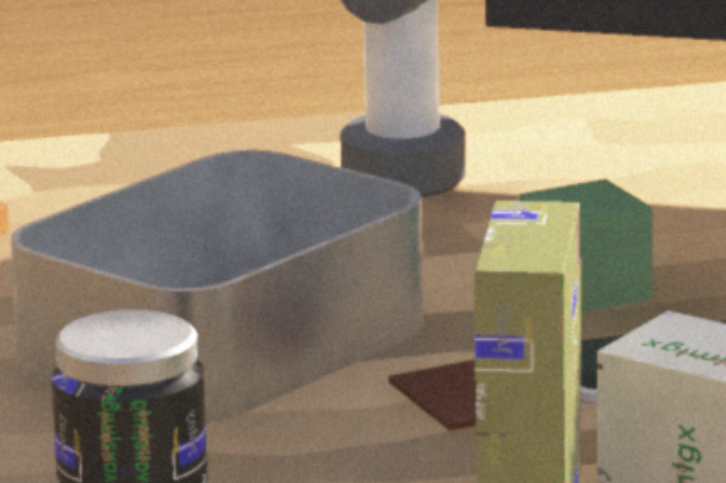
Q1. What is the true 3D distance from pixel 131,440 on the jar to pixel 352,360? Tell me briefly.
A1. Roughly 0.29 metres.

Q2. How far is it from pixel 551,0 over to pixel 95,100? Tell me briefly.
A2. roughly 2.49 metres

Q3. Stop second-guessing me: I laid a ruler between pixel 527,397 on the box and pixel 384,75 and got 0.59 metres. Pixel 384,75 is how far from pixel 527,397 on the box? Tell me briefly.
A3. 0.59 metres

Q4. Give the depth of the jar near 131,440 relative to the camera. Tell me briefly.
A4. It's 1.84 metres away.

